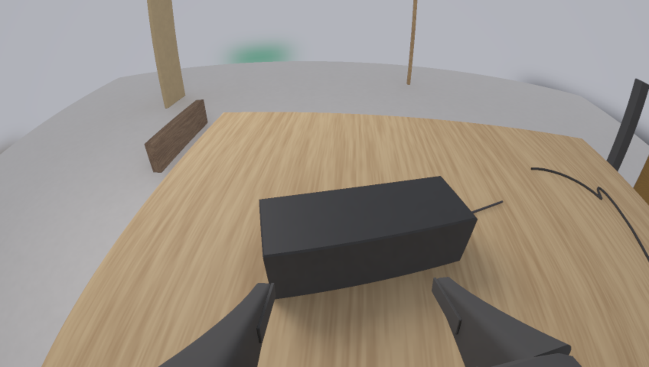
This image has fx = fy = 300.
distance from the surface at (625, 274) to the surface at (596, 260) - 1.8 in
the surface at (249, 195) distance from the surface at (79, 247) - 62 in
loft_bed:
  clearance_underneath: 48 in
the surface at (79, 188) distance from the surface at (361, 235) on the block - 90.9 in
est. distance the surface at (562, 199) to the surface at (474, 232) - 6.5 in
